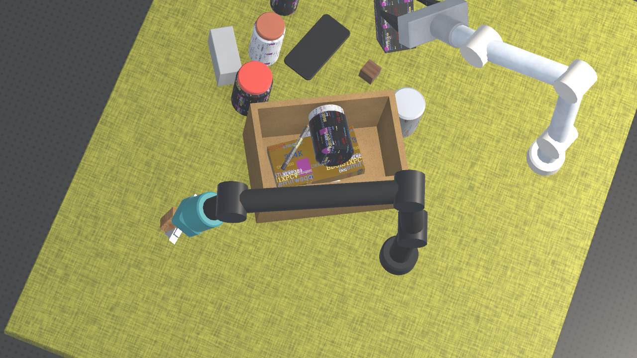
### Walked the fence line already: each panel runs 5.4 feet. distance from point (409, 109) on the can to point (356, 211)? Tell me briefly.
I'd say 0.8 feet.

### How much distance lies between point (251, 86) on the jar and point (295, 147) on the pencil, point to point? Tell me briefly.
Roughly 0.5 feet.

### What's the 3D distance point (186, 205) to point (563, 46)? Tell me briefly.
approx 3.2 feet

